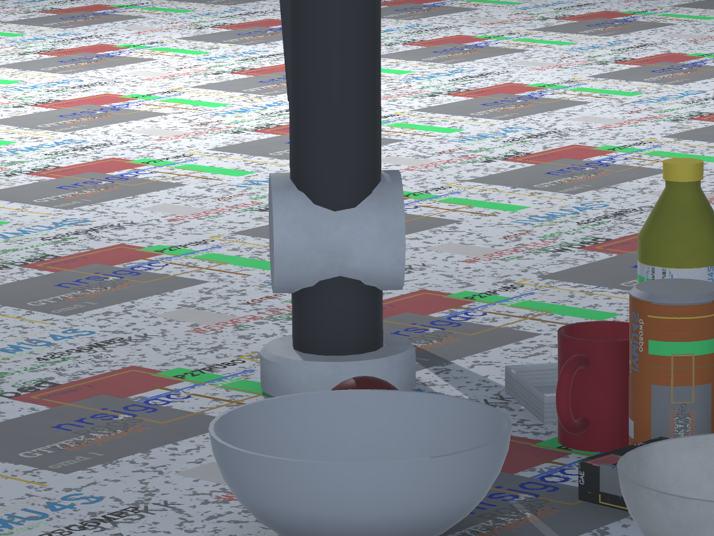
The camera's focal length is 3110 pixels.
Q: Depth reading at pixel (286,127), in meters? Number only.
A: 3.7
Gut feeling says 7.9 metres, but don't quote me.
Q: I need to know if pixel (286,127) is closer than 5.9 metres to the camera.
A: Yep
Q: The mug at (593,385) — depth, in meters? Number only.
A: 2.2
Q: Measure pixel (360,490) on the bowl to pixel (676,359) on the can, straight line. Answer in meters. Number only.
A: 0.3
